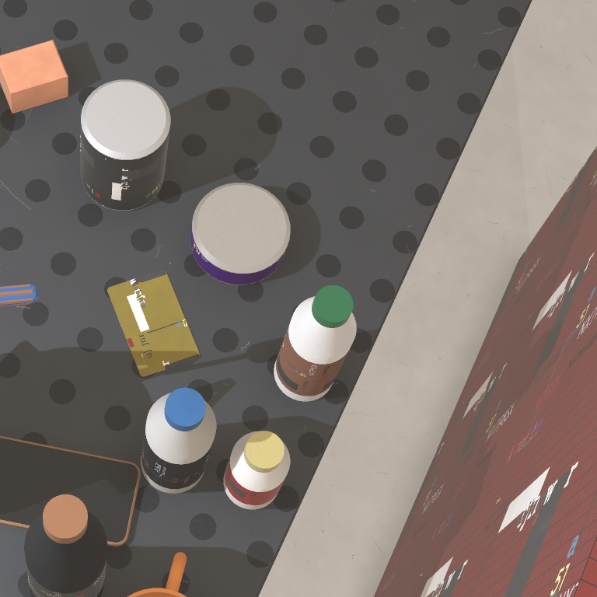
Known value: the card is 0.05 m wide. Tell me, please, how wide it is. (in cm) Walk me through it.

True span ≈ 5.0 cm (as stated)
There's nothing to calculate: the width is 5.0 cm.
